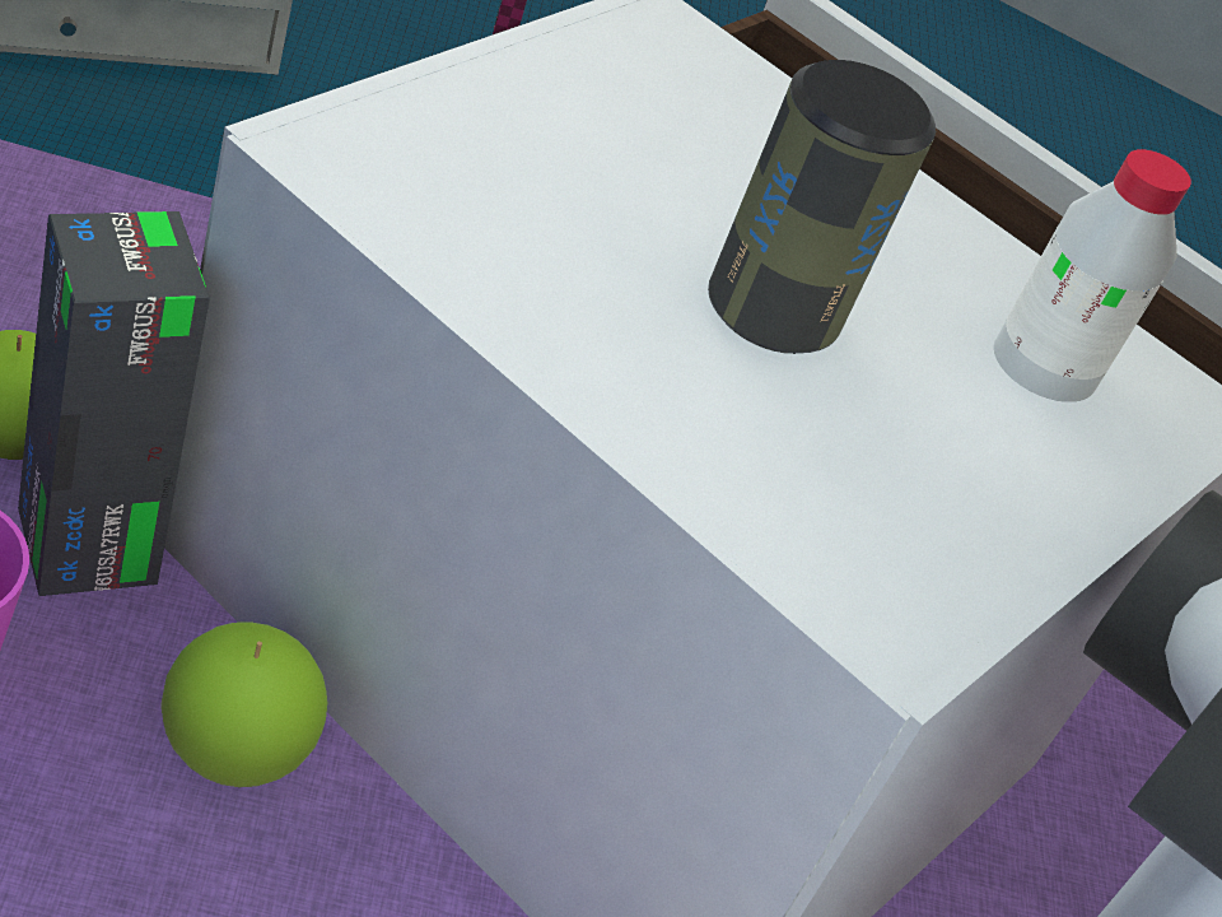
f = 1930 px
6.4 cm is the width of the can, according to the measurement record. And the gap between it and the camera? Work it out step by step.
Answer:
Actual span = 6.4 cm (given)
Edges: (752, 175), (884, 239)
Apparent span = sqrt((884 - 752)^2 + (239 - 175)^2) = 147 px
Distance from the camera = focal length * actual span / apparent span = 1930 * 6.4 / 147 = 84.0 cm
